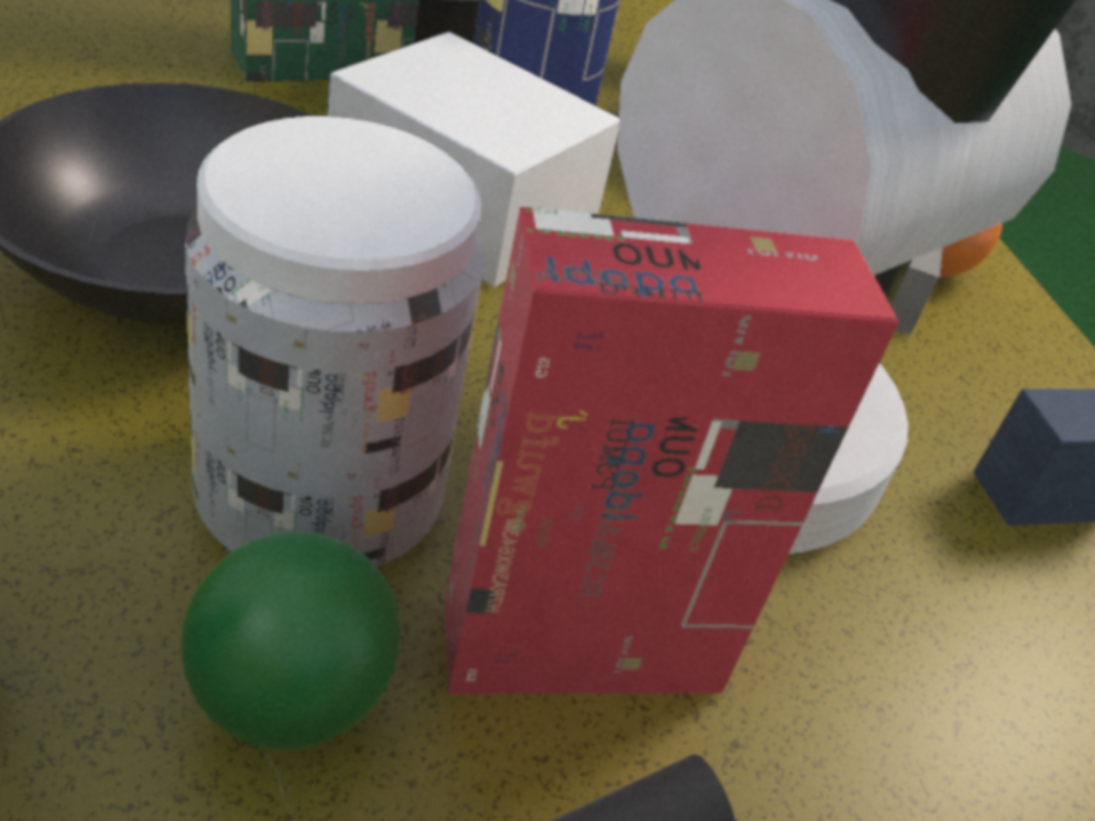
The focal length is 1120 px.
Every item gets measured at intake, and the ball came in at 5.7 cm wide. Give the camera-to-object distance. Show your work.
Actual span = 5.7 cm, as given
Endpoints: (211, 720), (369, 562)
Span in the image = √((369 - 211)² + (720 - 562)²) = 223 px
Distance from the camera = focal length · actual span / span in the image = 1120 · 5.7 / 223 = 28.6 cm
